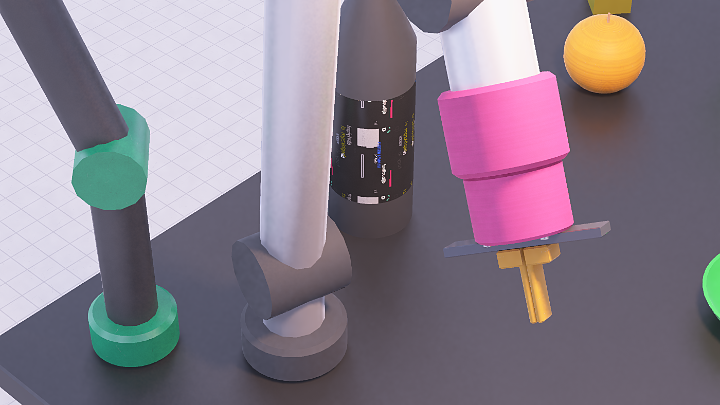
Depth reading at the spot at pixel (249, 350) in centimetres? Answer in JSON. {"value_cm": 119.6}
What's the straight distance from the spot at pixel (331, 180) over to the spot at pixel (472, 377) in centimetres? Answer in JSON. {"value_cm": 23}
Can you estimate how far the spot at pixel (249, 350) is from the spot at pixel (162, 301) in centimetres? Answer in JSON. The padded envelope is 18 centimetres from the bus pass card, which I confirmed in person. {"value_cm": 8.4}
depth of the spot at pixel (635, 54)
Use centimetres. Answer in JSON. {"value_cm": 146.2}
